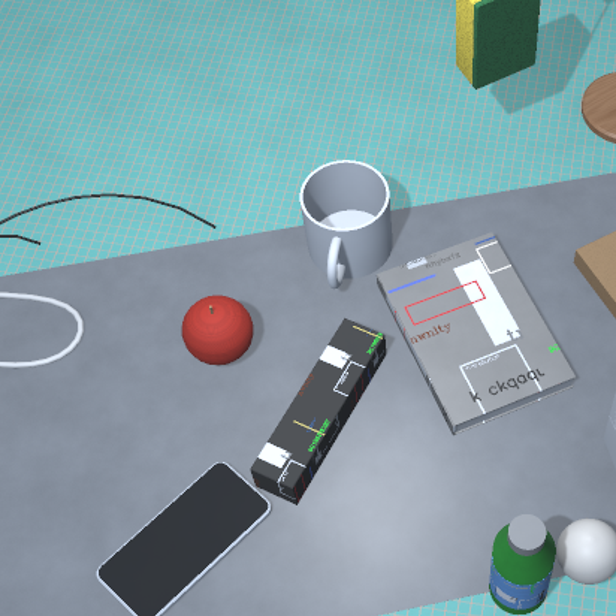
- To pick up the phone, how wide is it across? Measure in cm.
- Approx. 7 centimeters
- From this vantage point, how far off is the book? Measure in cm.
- Approx. 113.2 centimeters
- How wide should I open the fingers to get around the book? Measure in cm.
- Approx. 13 centimeters
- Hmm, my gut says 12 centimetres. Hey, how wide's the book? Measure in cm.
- Approx. 13 centimeters
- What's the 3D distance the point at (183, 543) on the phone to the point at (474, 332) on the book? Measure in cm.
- Approx. 33.7 centimeters
